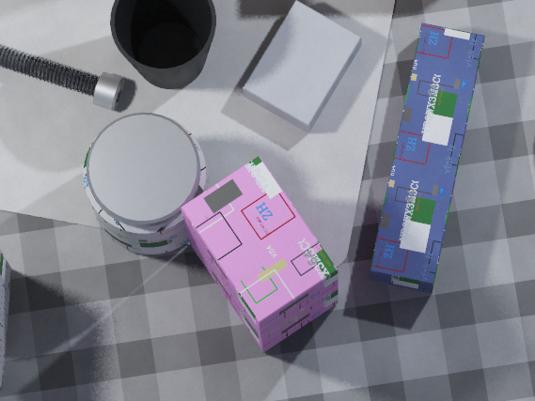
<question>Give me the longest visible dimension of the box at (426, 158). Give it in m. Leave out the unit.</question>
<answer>0.19</answer>
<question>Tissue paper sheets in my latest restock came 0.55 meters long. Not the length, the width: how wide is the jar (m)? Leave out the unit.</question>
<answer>0.08</answer>
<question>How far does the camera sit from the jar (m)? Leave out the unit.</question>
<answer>2.33</answer>
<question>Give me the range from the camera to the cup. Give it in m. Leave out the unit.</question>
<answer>2.47</answer>
